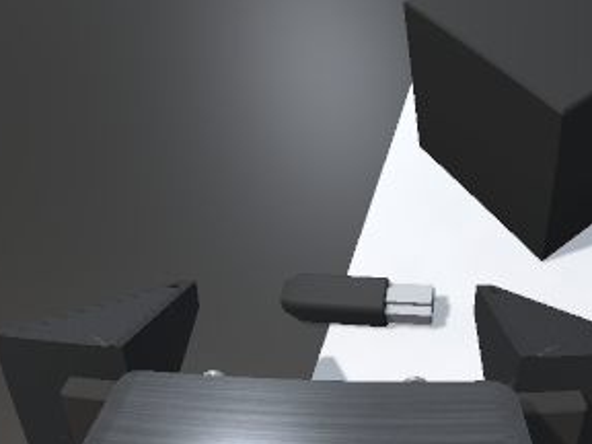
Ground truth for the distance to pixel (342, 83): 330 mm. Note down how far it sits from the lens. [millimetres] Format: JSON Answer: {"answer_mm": 330}
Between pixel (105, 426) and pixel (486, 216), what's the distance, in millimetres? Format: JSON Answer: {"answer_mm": 194}
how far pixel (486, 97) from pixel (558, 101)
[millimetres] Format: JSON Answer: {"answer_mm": 36}
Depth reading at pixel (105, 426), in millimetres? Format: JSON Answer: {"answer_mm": 100}
